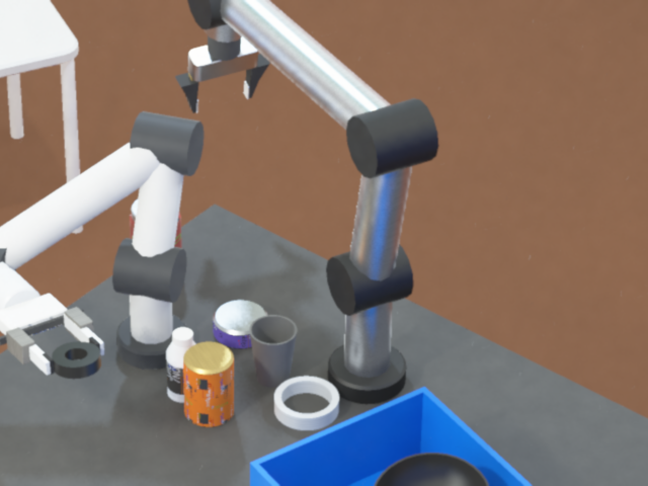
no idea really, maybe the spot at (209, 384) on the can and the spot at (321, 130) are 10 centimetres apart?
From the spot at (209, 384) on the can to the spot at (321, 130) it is 211 centimetres.
